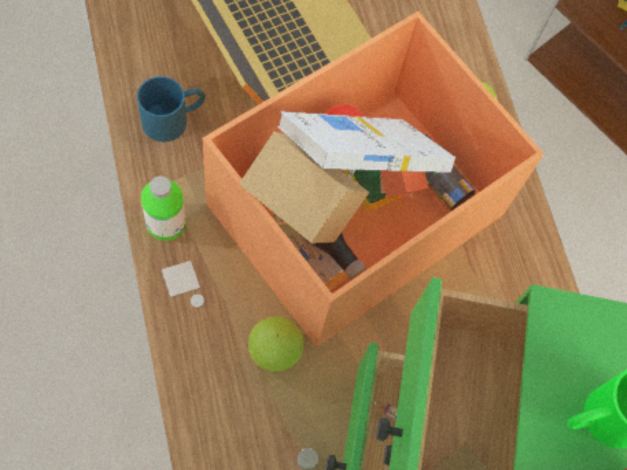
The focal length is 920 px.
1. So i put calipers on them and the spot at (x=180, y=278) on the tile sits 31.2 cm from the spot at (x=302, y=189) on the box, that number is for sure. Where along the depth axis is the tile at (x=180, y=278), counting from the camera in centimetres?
The depth is 145.5 centimetres.
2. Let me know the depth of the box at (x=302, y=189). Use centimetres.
The depth is 124.9 centimetres.
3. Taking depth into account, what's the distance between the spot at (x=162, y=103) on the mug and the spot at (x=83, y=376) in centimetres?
83.7 centimetres
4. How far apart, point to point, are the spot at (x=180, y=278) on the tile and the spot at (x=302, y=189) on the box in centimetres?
It comes to 31.2 centimetres.
